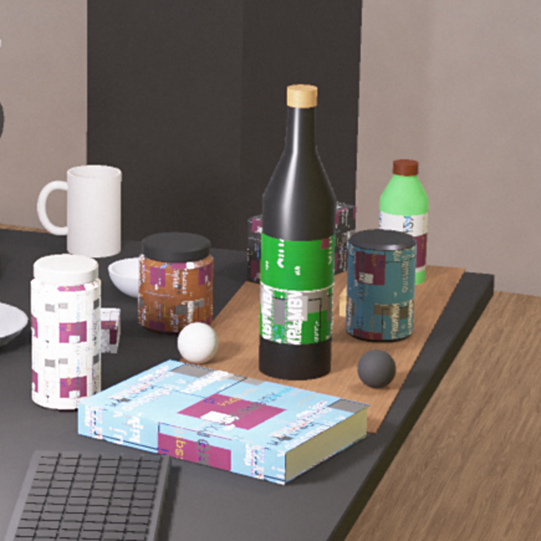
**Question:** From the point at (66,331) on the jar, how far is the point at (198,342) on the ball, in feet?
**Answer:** 0.7 feet

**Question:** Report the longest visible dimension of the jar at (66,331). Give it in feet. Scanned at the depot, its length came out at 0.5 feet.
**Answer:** 0.5 feet

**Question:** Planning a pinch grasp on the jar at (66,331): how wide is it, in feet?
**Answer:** 0.2 feet

